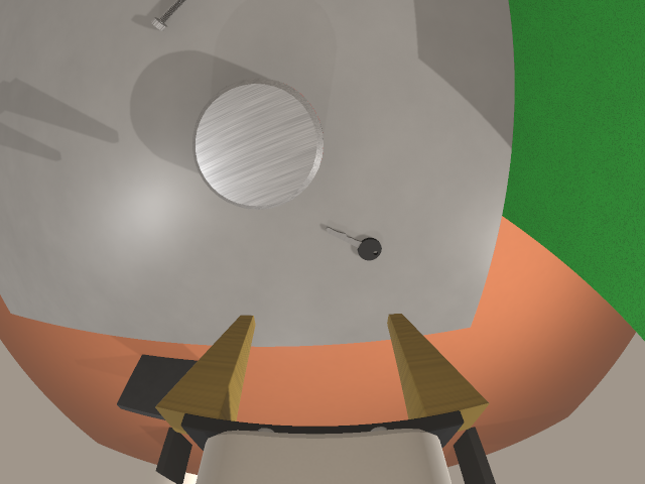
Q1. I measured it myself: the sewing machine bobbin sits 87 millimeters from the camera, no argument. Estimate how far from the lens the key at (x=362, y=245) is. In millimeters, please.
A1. 222 millimeters

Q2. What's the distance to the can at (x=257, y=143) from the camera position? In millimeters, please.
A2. 153 millimeters

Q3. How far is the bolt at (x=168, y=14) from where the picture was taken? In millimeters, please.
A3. 127 millimeters

